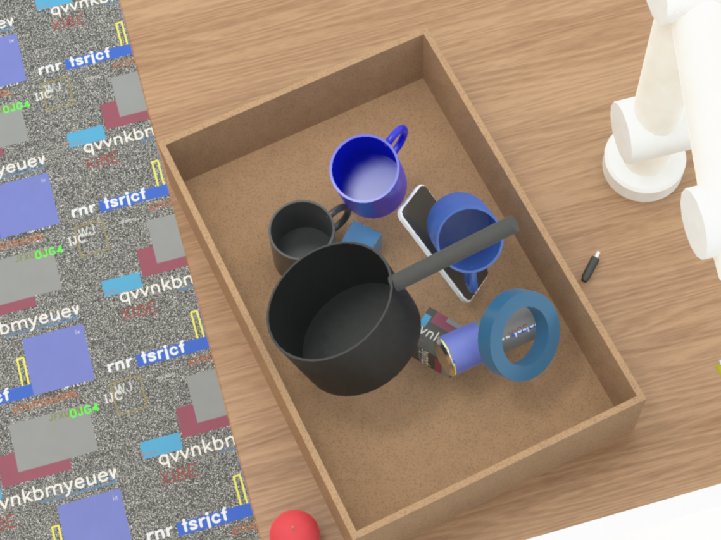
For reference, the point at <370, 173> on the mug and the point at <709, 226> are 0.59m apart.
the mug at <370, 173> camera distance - 2.5m.
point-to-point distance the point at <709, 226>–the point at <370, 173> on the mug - 0.59m.
